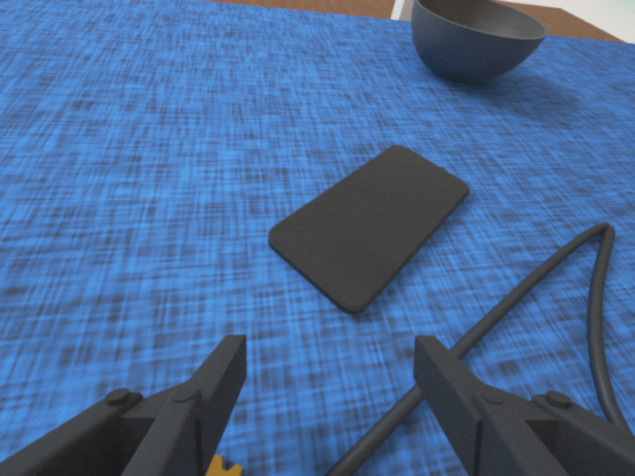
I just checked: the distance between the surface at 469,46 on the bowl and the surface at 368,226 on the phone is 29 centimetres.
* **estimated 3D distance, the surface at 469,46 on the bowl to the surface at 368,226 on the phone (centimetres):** 29
